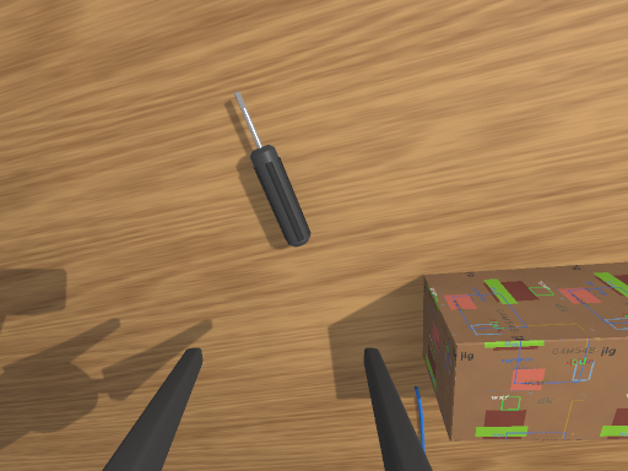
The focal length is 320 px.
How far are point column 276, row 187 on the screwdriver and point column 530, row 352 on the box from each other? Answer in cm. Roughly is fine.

Approx. 18 cm.

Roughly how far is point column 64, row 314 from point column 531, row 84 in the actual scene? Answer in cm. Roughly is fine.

Approx. 41 cm.

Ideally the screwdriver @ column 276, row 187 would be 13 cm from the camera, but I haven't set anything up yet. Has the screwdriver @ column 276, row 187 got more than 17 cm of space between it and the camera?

Yep.

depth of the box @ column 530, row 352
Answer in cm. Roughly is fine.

Approx. 18 cm.

